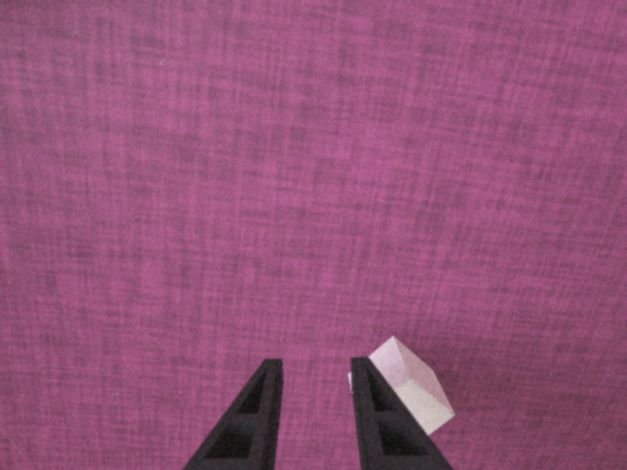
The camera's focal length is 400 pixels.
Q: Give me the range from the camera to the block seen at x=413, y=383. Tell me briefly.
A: Roughly 15.6 cm from the viewpoint.
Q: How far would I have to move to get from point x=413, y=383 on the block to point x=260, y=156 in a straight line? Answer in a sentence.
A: The distance is about 10.7 cm.
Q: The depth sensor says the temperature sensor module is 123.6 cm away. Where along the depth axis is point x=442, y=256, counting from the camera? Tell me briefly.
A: Around 16.9 cm.
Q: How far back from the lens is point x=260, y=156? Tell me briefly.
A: 15.1 cm or so.
